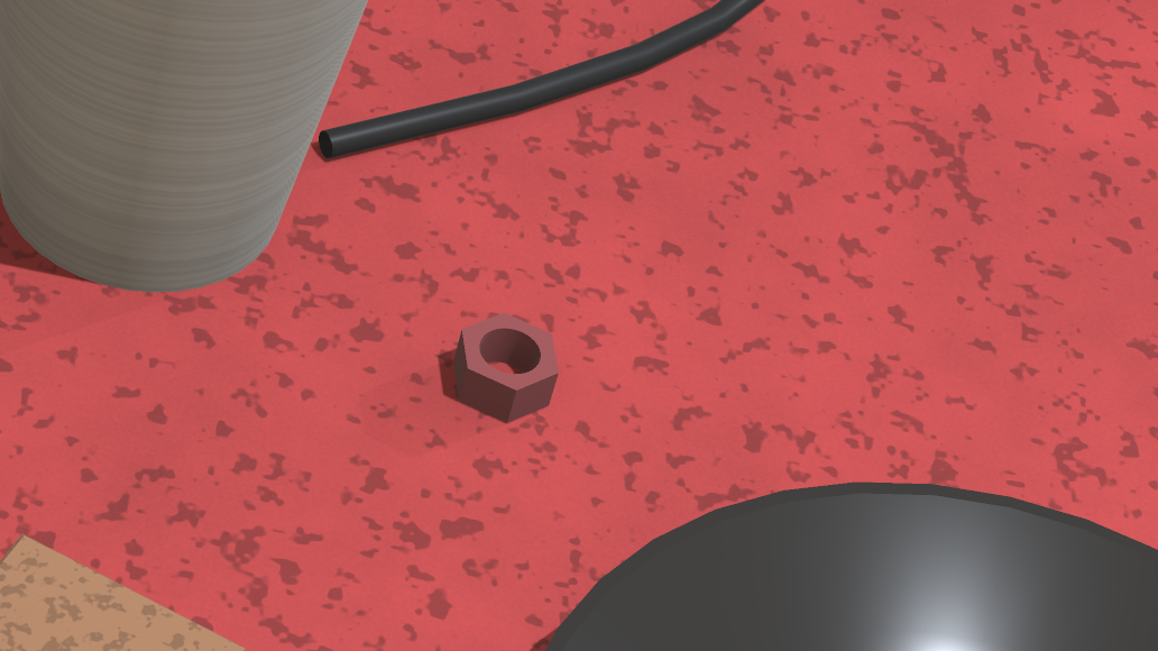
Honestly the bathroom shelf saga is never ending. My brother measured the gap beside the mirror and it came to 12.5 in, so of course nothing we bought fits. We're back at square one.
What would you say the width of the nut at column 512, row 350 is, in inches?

0.9 in

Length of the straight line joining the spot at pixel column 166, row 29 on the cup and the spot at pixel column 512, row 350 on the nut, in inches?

4.5 in

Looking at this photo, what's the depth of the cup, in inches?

28.3 in

